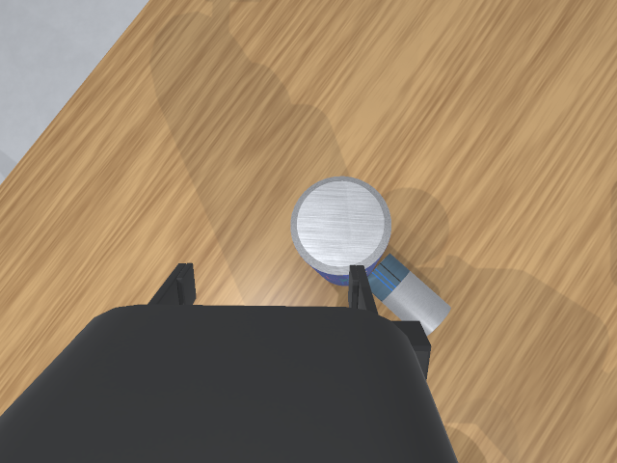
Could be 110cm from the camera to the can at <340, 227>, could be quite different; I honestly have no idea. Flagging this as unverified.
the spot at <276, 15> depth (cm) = 38.2
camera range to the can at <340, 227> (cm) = 20.2
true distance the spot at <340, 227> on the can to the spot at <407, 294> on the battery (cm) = 11.5
